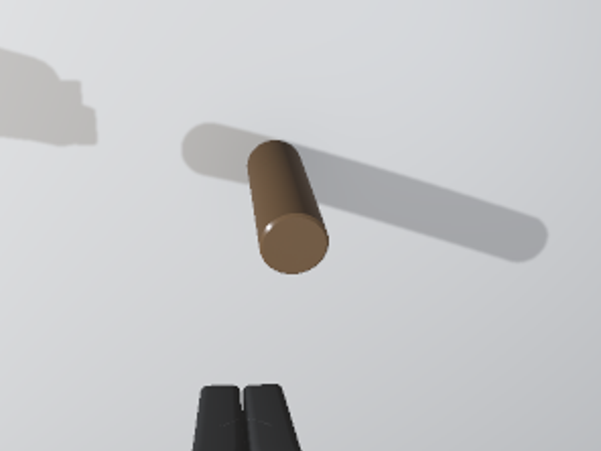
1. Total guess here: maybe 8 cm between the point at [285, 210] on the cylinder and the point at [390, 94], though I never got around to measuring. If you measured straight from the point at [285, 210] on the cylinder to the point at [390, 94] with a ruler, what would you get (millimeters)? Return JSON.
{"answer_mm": 98}
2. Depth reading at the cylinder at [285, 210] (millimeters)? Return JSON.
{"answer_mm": 230}
